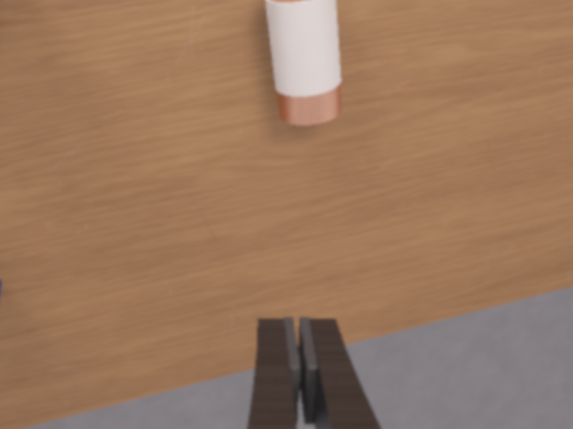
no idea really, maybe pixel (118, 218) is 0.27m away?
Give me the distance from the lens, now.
0.346m.
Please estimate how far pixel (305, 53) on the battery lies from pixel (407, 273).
0.19m.
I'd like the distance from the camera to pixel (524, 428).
1.771m.
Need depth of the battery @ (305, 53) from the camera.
0.299m.
